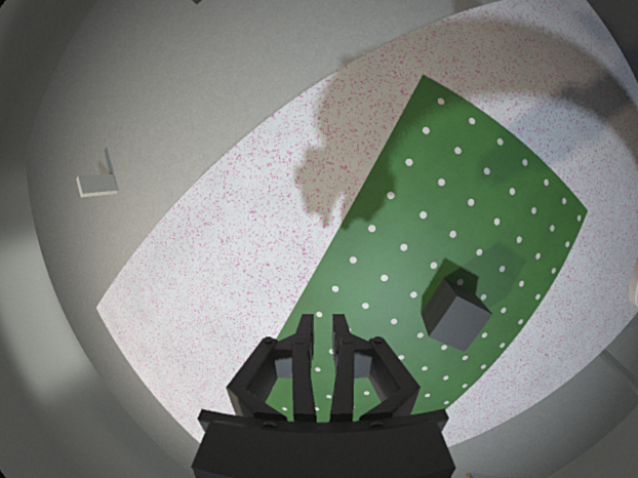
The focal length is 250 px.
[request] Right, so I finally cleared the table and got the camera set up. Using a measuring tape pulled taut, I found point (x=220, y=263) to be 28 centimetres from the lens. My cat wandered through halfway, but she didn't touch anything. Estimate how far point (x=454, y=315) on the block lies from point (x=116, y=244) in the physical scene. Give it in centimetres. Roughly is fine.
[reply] about 219 centimetres
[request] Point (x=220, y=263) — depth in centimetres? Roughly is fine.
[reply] 28 centimetres
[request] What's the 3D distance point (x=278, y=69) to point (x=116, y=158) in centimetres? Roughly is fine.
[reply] about 140 centimetres
